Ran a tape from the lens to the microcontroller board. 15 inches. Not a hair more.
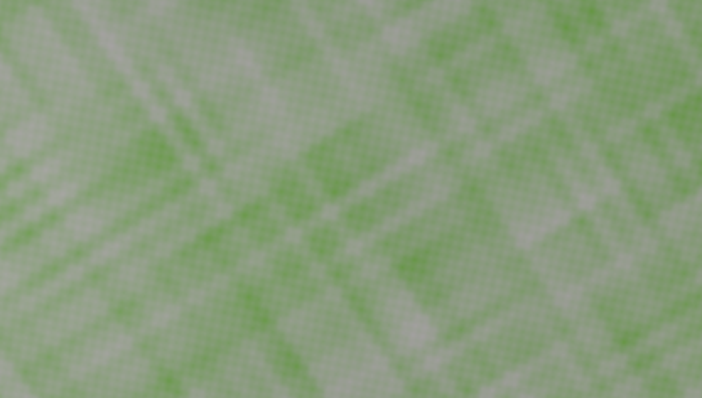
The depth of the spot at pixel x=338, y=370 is 8 inches.
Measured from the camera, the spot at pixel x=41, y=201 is 7 inches away.
